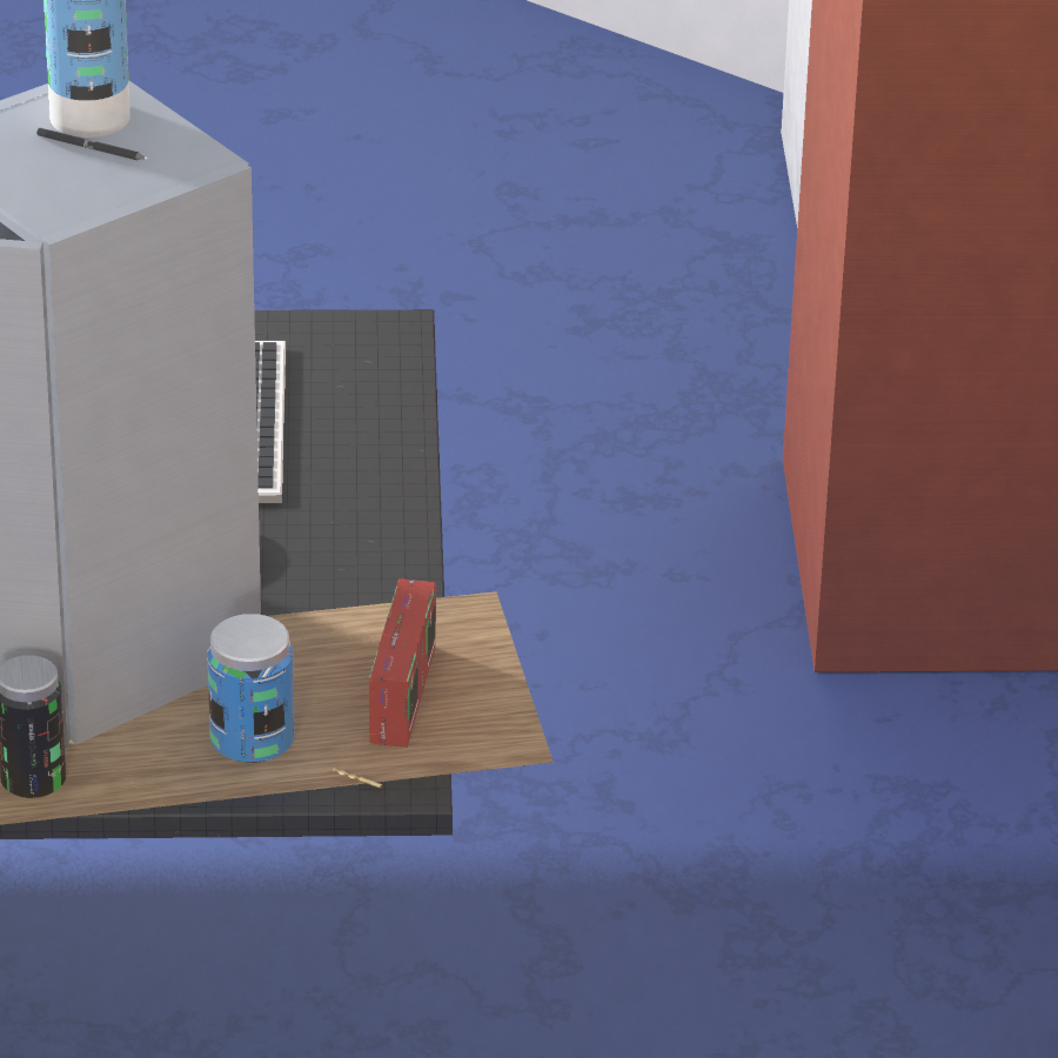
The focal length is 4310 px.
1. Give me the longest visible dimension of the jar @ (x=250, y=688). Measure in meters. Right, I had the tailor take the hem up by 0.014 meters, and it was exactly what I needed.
0.15
